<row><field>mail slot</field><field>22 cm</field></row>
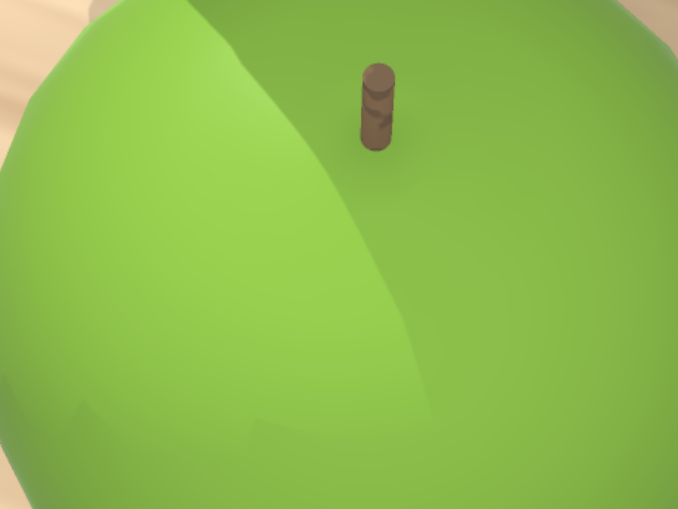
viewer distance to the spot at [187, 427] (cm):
20
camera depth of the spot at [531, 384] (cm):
20
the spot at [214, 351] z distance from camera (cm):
20
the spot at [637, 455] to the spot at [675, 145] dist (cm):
3
